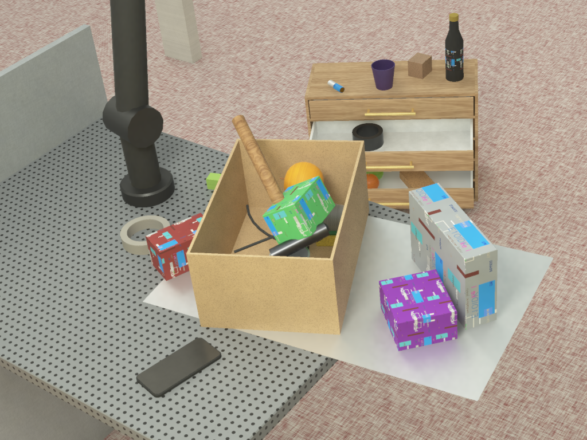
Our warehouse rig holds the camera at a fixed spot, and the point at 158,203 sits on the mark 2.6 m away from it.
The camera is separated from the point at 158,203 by 2.6 m.
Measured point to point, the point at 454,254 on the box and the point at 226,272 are 0.45 m apart.
